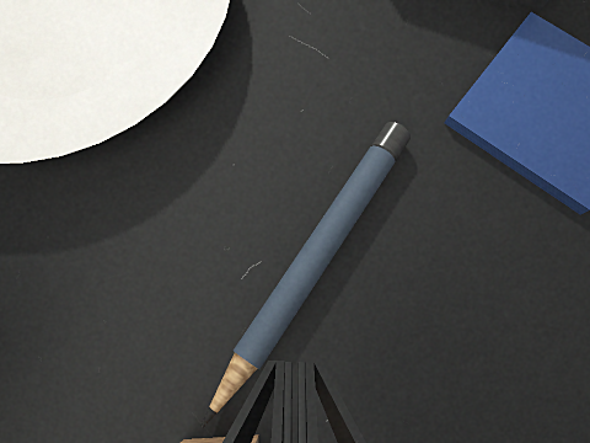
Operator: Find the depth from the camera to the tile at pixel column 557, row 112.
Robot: 8.5 inches
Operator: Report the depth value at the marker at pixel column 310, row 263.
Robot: 7.5 inches
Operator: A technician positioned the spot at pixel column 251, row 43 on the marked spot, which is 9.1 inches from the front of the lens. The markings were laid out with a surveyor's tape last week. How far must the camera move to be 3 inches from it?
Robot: 6.1 inches
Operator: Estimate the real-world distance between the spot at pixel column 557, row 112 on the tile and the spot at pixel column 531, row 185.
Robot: 1.3 inches
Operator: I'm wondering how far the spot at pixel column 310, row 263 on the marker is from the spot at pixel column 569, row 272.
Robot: 4.2 inches
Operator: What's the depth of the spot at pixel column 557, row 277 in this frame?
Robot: 8 inches
